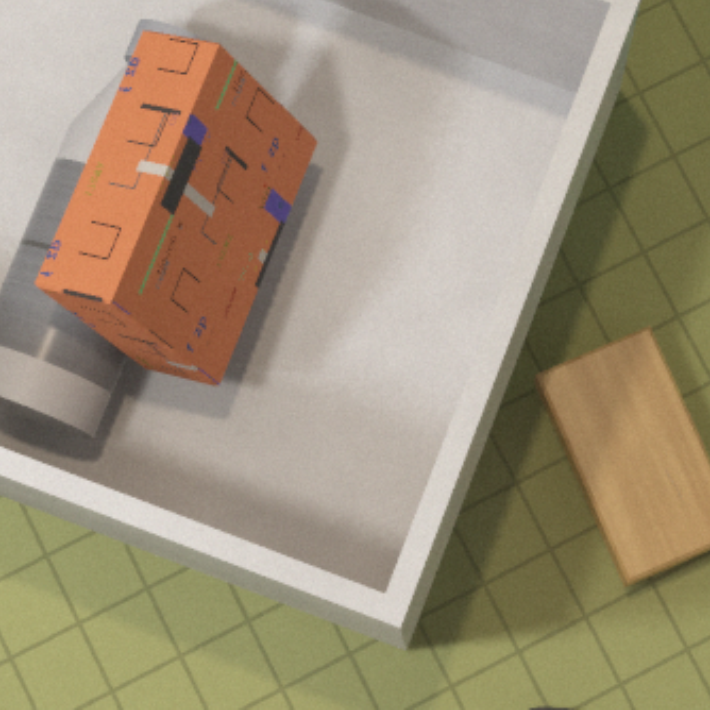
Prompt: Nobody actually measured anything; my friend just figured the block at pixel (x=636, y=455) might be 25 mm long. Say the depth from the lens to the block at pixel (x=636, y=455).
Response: 922 mm.

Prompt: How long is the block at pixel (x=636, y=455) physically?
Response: 73 mm.

